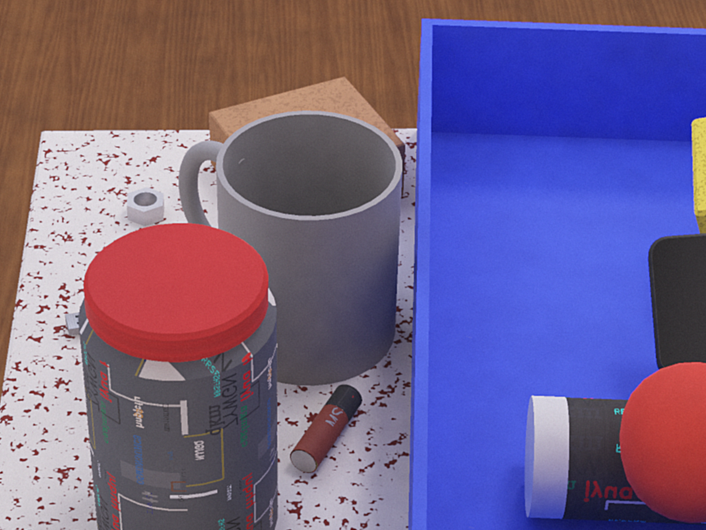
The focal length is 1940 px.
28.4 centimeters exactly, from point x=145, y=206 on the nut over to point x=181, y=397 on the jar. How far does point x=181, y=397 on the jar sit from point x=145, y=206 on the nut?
Straight line: 28.4 centimeters.
